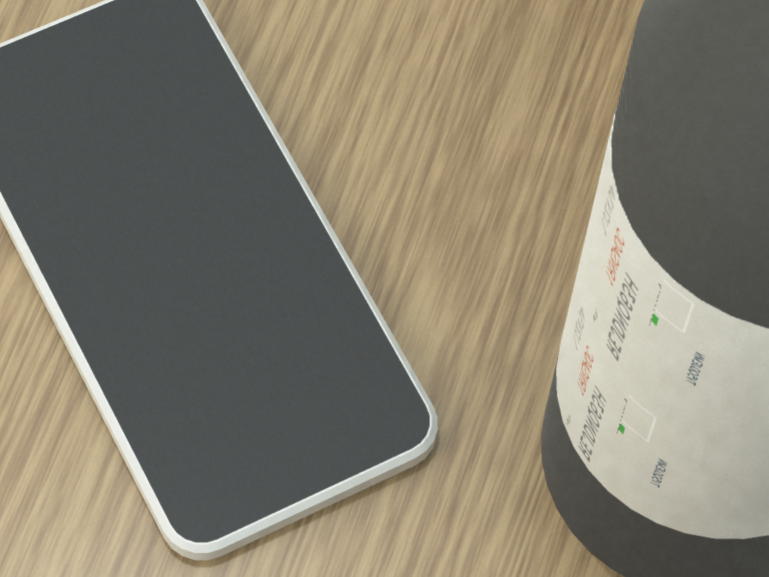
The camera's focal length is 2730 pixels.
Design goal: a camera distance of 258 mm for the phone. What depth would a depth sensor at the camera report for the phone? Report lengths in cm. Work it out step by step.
Actual span ≈ 7.3 cm
Opposite edges: (58, 329), (314, 198)
Apparent span = √((314 - 58)² + (329 - 198)²) = 288 px
Distance = focal length × actual span / apparent span = 2730 × 7.3 / 288 = 69.2 cm
